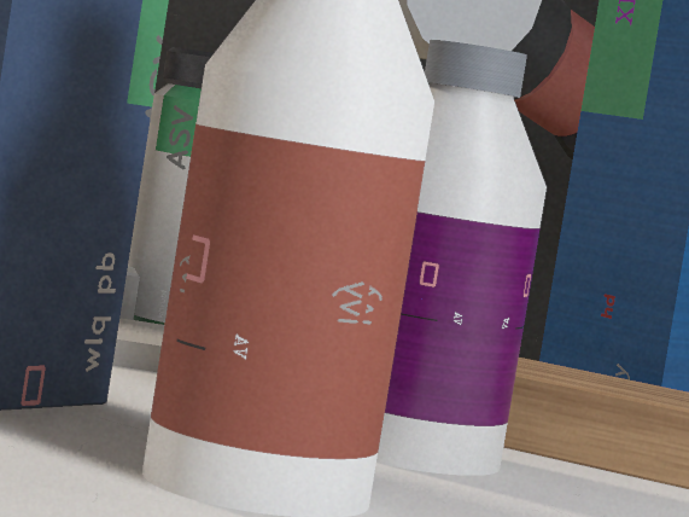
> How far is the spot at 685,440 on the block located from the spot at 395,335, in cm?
Approximately 15.6 cm
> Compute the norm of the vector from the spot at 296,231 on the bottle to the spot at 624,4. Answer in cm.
Approximately 27.3 cm
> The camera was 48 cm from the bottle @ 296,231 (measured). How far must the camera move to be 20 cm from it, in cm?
28 cm
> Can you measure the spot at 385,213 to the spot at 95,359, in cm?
Approximately 14.8 cm
